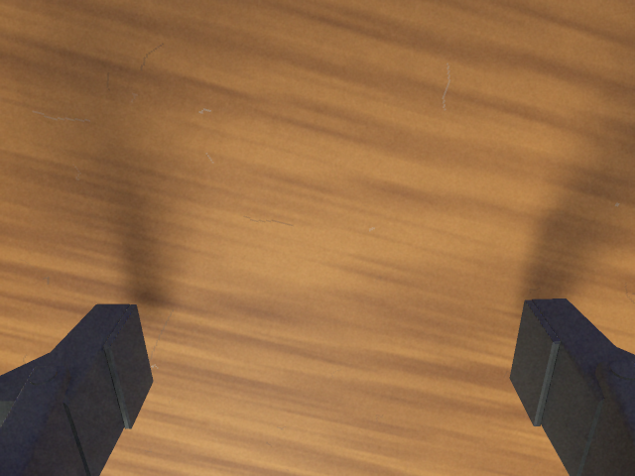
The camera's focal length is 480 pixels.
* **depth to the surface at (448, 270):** 12.3 cm
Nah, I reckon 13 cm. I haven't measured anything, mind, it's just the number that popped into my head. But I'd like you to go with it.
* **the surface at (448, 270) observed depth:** 12.3 cm
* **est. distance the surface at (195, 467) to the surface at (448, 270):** 10.5 cm
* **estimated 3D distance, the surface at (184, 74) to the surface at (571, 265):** 10.3 cm
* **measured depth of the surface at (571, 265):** 12.1 cm
